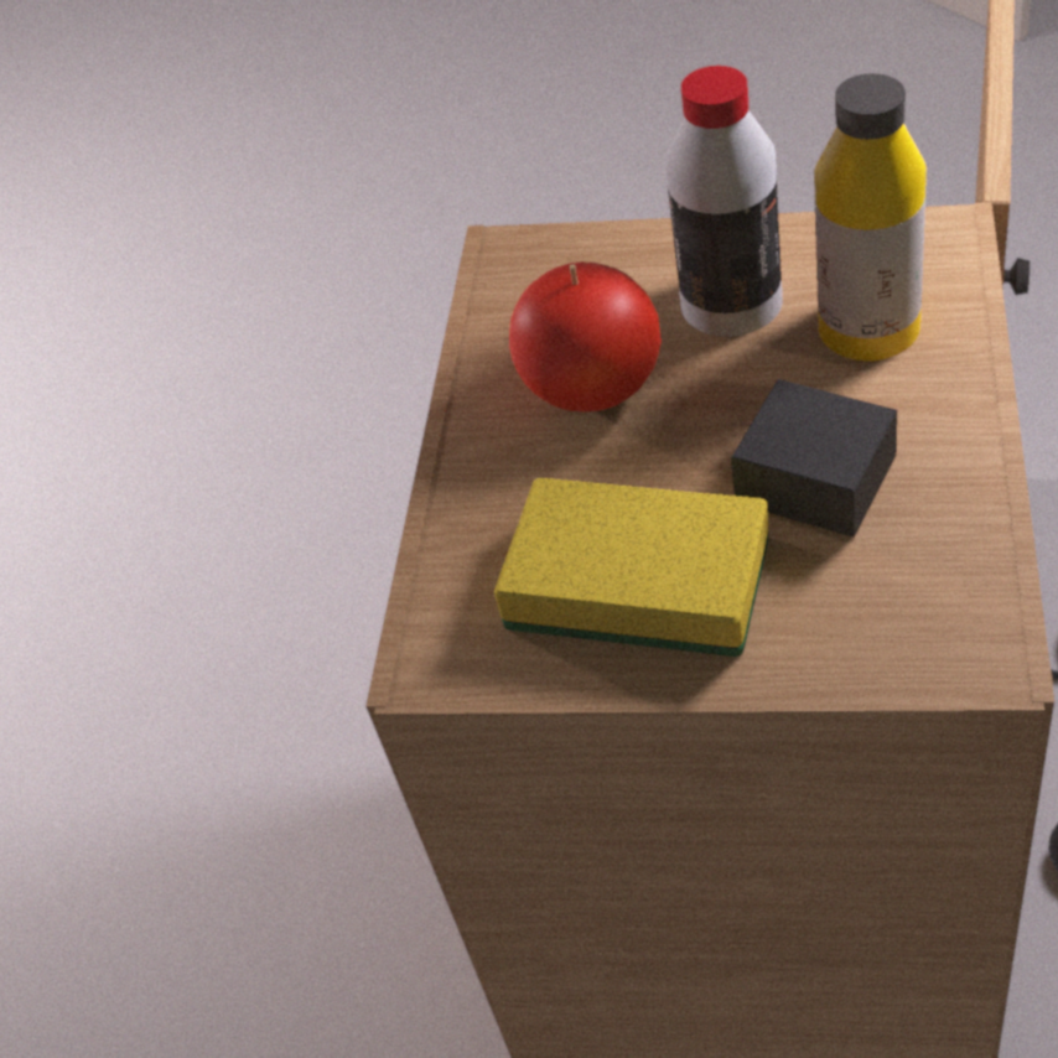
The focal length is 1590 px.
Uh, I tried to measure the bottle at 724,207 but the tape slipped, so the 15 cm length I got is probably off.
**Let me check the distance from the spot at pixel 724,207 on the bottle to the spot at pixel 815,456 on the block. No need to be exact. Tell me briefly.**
Around 13 cm.

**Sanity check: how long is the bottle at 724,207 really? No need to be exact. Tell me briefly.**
Roughly 13 cm at its longest.

